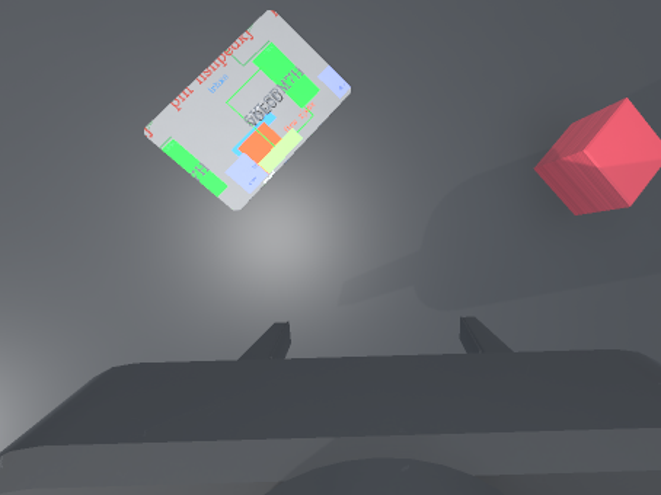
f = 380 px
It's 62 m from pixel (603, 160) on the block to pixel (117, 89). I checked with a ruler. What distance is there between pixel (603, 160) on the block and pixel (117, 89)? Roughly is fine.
It looks closer to 0.23 m, so I'd double-check that 62 m.
